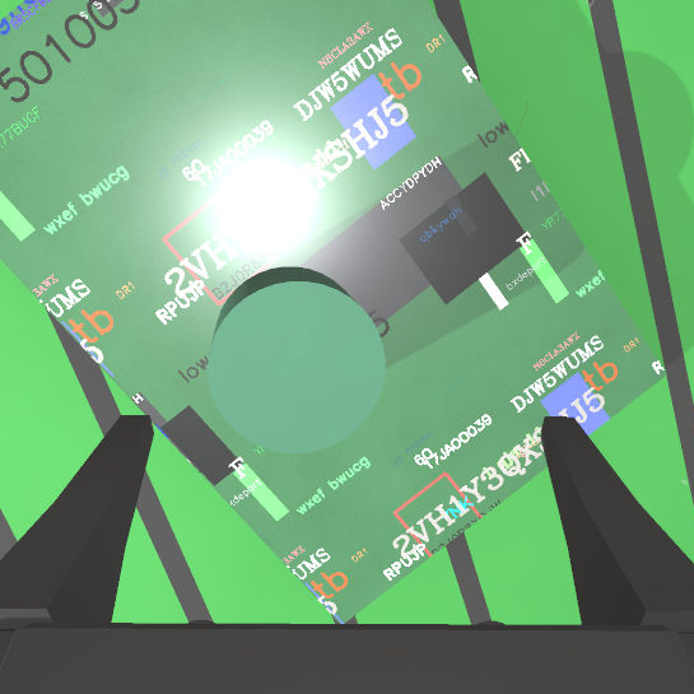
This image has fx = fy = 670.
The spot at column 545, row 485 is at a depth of 0.29 m.
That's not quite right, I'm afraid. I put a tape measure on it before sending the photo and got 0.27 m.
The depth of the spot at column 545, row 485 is 0.27 m.
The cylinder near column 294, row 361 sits 0.18 m from the camera.
